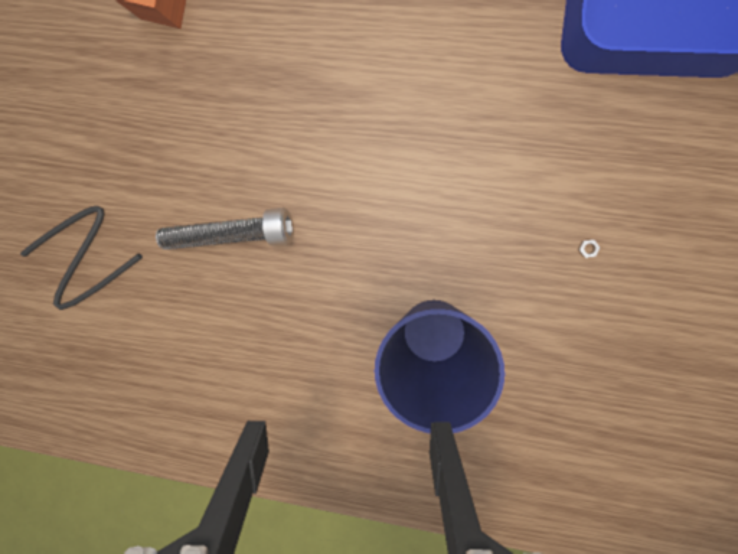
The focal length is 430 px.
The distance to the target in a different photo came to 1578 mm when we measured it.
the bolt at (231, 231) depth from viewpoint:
361 mm
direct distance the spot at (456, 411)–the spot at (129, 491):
1274 mm
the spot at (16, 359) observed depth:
426 mm
